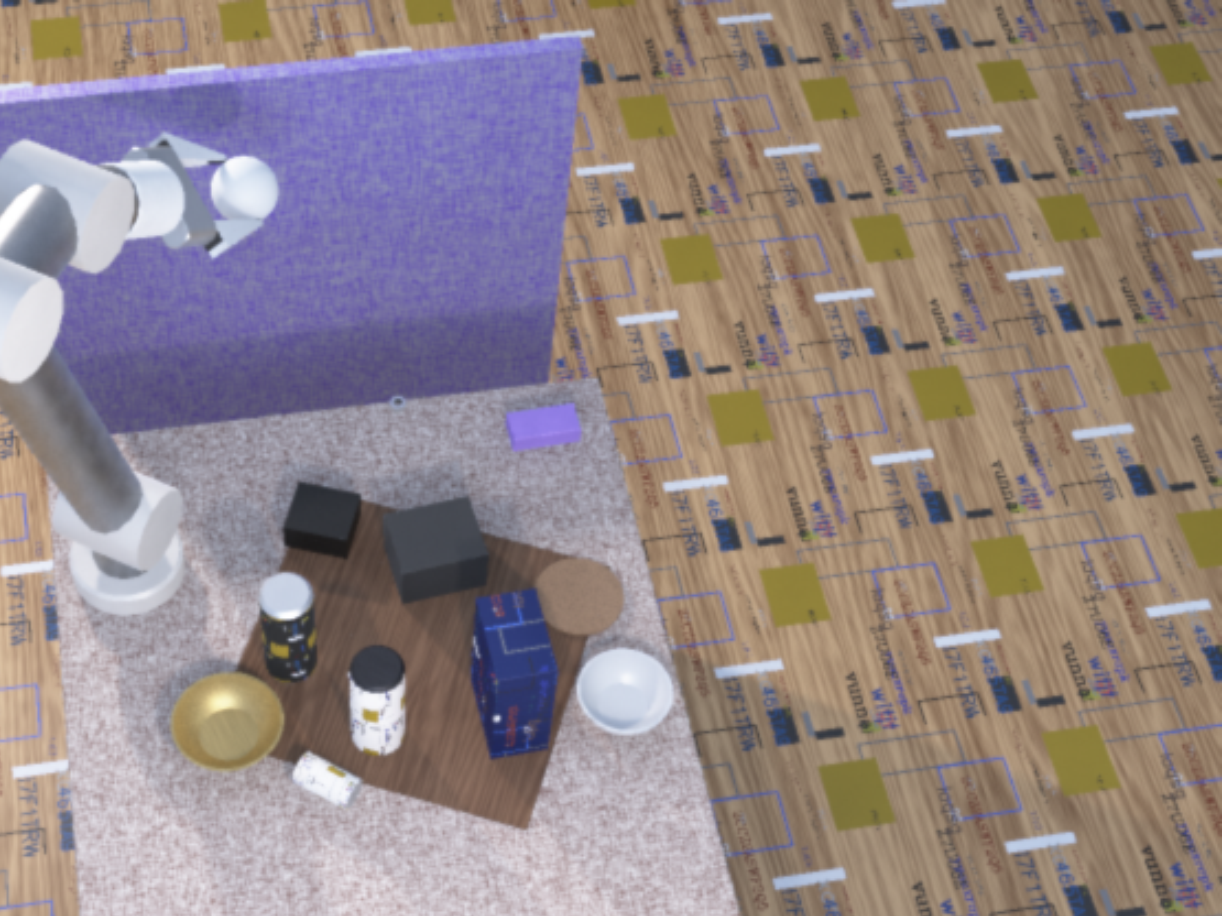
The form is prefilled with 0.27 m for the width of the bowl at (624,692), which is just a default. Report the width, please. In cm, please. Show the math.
Depth ≈ 207.9 cm
Edge pixels: (577, 692), (672, 692)
Size in the image = 672 − 577 = 95 px
Focal length ≈ 2050 px
True size = depth × size in the image / focal length = 207.9 × 95 / 2050 = 9.6 cm
